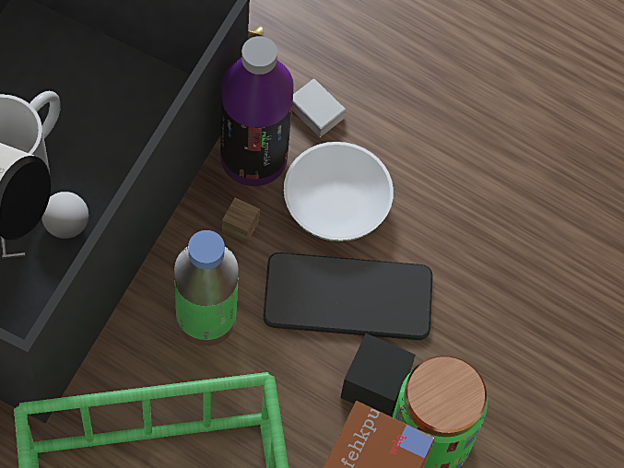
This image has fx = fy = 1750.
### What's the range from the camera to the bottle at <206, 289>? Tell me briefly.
Close to 4.8 ft.

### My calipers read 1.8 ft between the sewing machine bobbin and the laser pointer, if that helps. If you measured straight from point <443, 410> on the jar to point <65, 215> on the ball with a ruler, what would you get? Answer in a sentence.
I'd say 1.3 ft.

